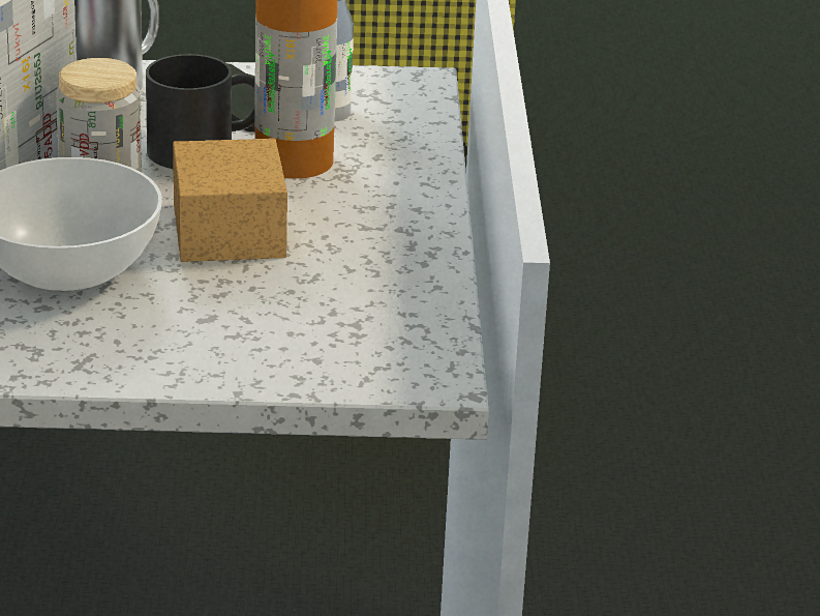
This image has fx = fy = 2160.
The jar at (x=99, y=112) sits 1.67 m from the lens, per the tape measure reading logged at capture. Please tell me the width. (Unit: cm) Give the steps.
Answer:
Depth ≈ 167.0 cm (your figure)
Endpoints: (57, 116), (140, 114)
Size in the image = √((140 - 57)² + (116 - 114)²) = 83 px
True size = depth × size in the image / focal length = 167.0 × 83 / 2160 = 6.4 cm
